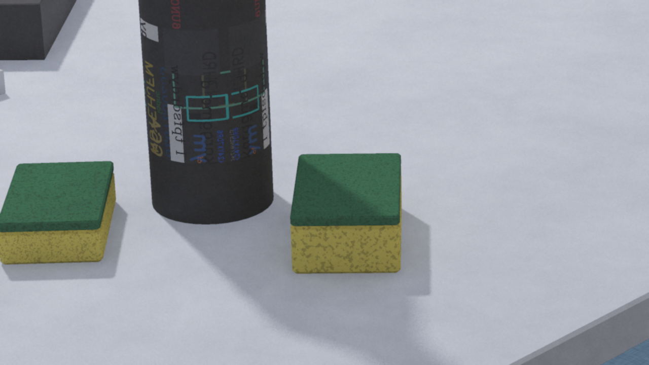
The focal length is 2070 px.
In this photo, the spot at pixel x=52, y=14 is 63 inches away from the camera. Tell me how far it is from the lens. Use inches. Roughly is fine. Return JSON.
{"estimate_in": 63}
